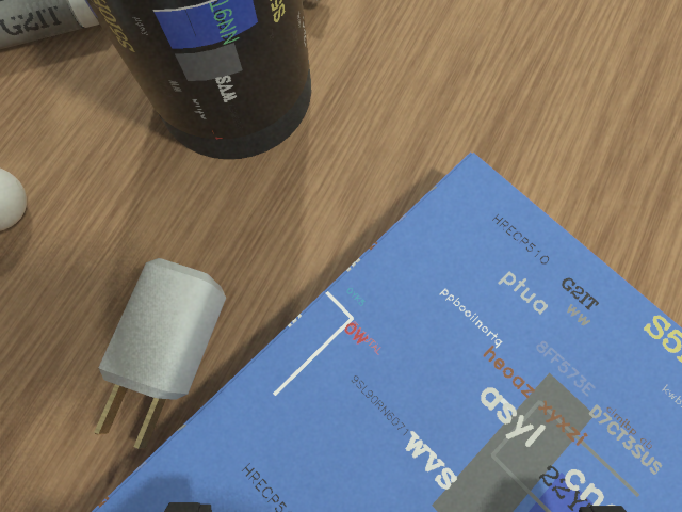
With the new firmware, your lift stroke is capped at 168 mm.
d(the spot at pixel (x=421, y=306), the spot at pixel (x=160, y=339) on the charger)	76 mm.
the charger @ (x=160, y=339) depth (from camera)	145 mm.
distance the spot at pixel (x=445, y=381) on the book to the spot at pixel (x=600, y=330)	48 mm.
